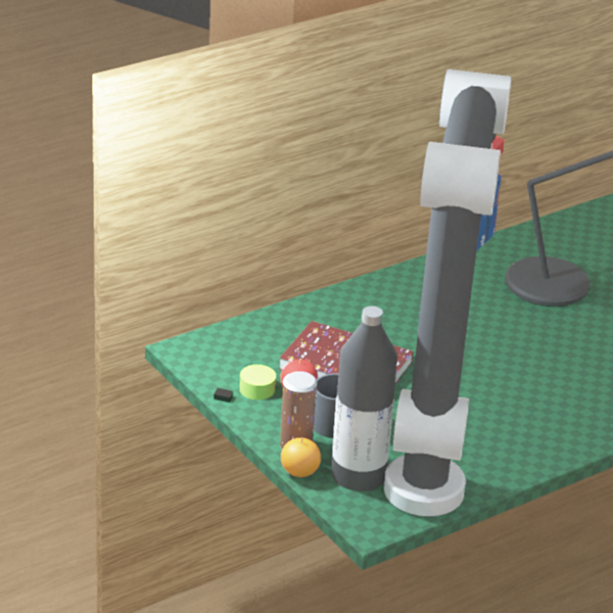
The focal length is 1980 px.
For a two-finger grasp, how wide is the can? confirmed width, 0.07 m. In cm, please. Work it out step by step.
True size: about 7.0 cm (from the question)
There's nothing to calculate: the width is 7.0 cm.
